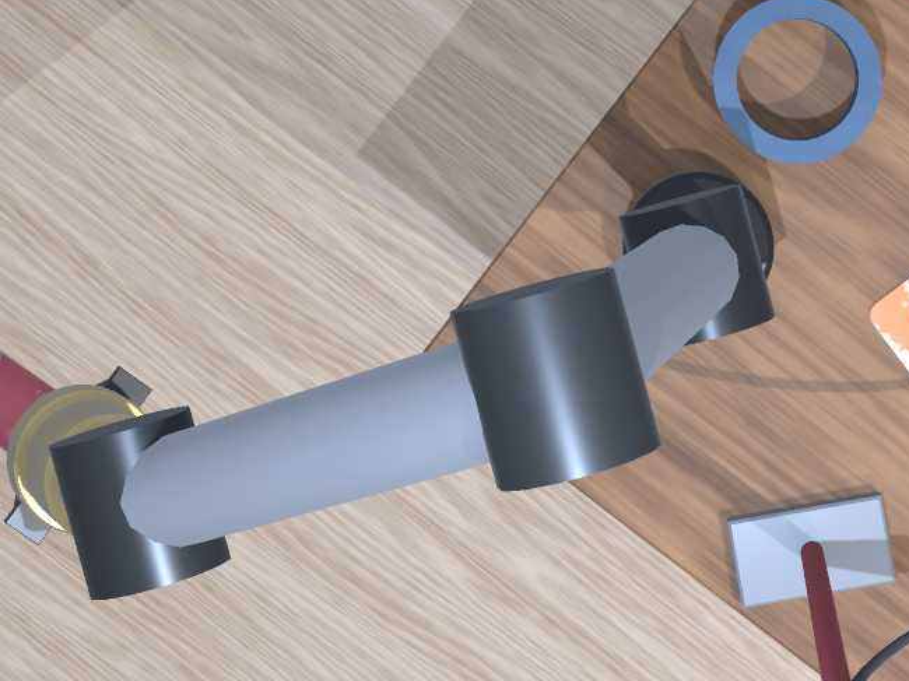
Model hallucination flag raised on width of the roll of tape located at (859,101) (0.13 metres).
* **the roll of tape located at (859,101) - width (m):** 0.1
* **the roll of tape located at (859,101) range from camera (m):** 1.73
